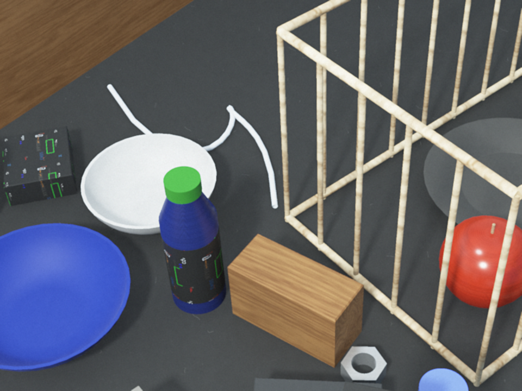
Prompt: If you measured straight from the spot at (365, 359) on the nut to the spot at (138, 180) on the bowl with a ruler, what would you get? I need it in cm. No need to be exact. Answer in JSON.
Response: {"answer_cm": 31}

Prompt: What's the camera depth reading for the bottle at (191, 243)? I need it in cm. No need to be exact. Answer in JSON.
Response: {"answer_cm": 74}

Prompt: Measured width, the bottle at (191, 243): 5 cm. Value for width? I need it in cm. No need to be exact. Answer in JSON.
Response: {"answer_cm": 5}

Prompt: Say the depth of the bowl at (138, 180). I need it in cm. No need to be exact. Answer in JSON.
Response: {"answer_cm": 97}

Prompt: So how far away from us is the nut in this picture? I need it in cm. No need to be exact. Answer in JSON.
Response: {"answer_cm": 80}

